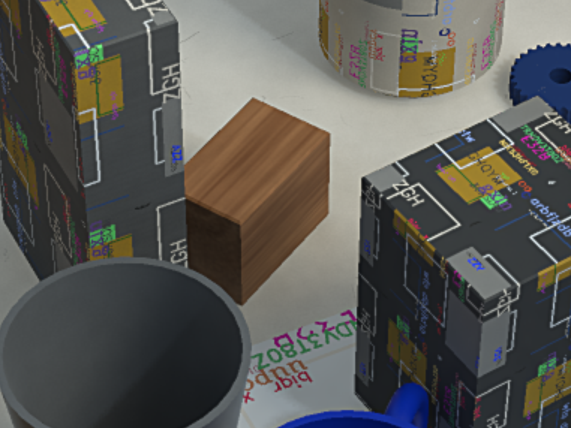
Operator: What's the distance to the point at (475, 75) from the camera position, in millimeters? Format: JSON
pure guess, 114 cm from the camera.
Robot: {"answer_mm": 1032}
